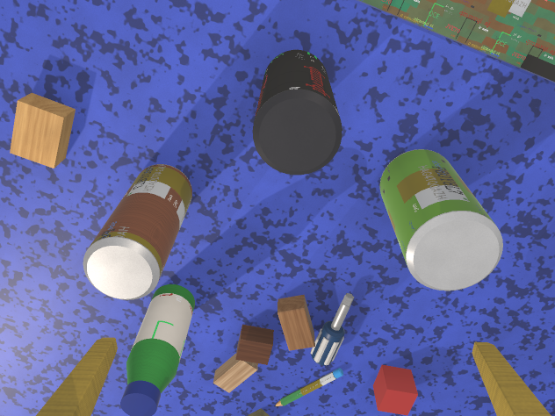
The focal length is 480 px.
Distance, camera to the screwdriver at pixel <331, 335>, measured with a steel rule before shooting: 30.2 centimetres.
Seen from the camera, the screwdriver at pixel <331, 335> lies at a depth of 30.2 centimetres.
